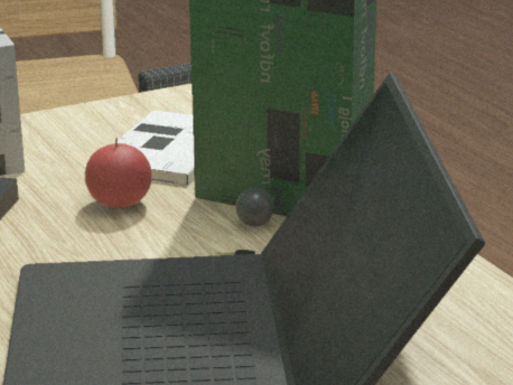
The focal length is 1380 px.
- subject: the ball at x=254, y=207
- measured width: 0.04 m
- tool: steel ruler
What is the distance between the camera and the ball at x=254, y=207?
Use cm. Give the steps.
True size ~ 4.0 cm (as stated)
Opposite edges: (235, 207), (273, 207)
Size in the image = 273 - 235 = 38 px
Distance from the camera = focal length * true size / size in the image = 1380 * 4.0 / 38 = 145.3 cm
